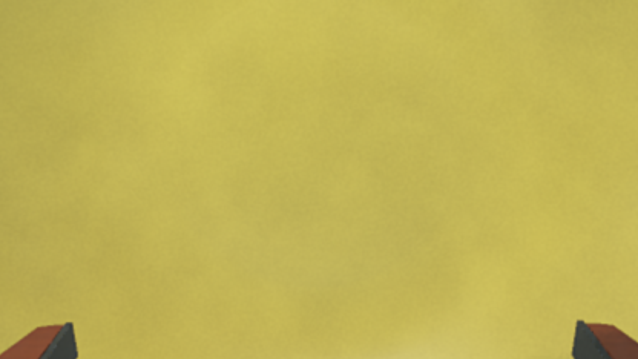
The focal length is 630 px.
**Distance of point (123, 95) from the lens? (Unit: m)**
0.159 meters

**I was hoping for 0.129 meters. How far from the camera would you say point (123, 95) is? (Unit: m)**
0.159 meters

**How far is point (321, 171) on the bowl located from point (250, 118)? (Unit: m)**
0.023 meters

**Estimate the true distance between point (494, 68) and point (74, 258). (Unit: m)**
0.117 meters

